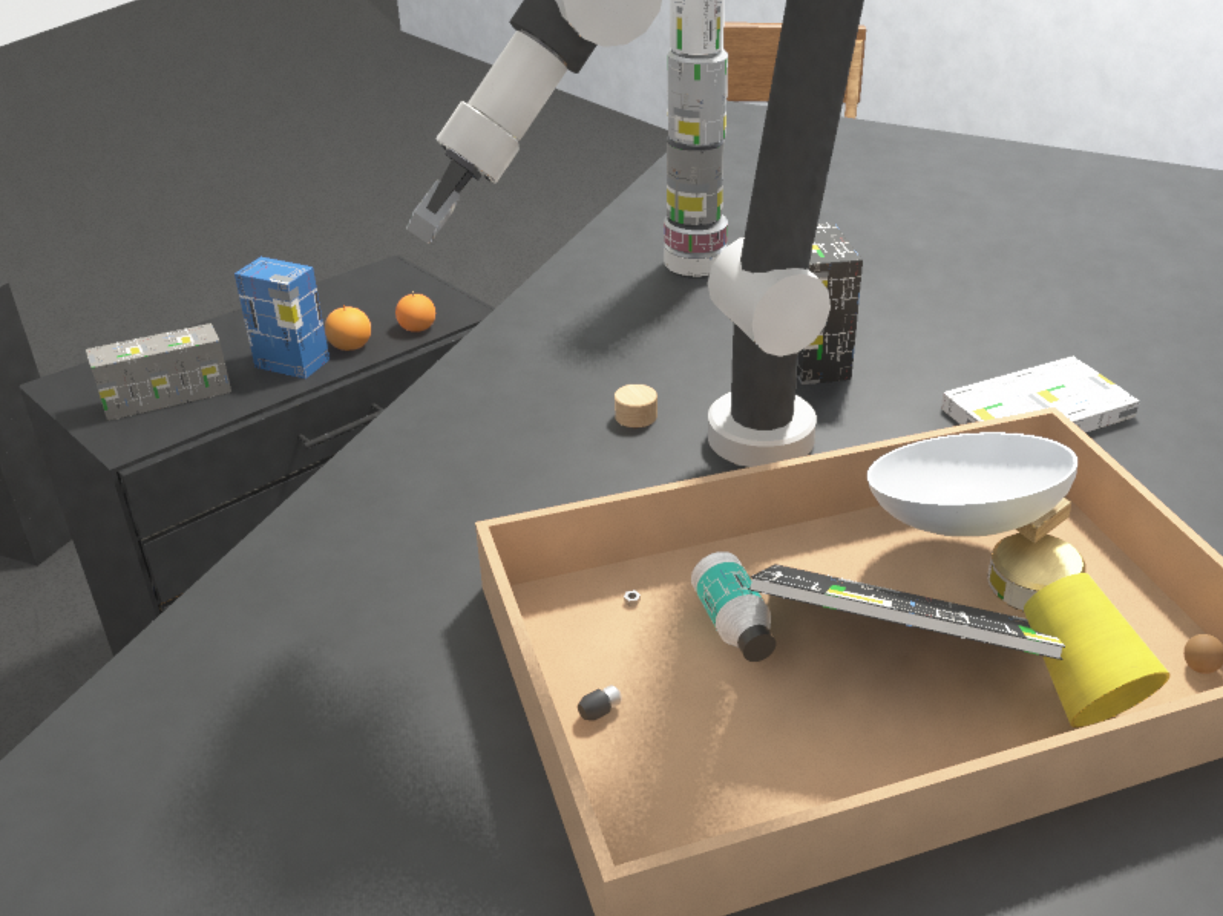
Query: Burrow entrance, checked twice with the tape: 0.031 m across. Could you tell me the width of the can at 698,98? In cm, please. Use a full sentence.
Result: The true width of the can at 698,98 is 7 centimetres.
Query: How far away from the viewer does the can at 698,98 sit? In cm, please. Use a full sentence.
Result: Seen from the camera, the can at 698,98 lies at a depth of 153 centimetres.
